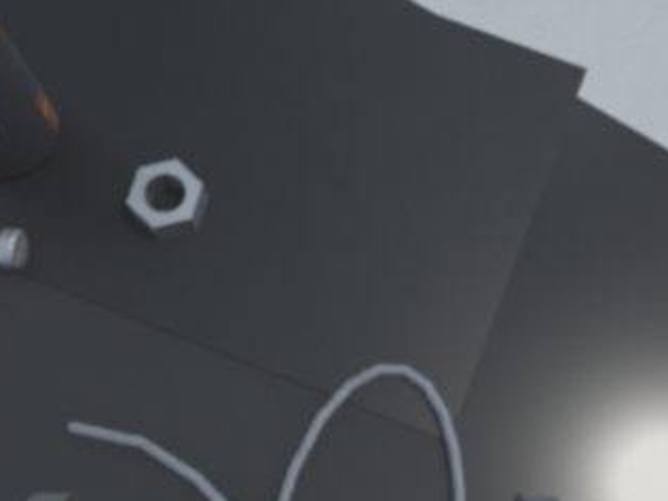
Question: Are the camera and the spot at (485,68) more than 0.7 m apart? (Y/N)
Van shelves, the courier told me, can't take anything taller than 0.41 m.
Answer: N

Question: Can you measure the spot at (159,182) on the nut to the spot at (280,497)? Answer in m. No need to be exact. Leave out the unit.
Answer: 0.17

